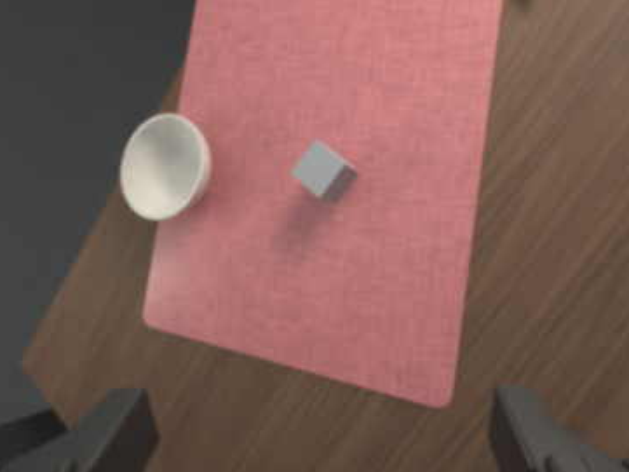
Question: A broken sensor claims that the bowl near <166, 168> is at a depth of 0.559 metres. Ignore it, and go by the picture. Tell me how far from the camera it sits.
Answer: The range from the camera to the bowl near <166, 168> is 0.423 metres.

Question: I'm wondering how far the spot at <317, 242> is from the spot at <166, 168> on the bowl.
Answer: Going straight from the spot at <166, 168> on the bowl to the spot at <317, 242> covers 0.194 metres.

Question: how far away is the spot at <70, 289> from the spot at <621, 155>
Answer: The Euclidean distance from the spot at <621, 155> to the spot at <70, 289> measures 0.558 metres.

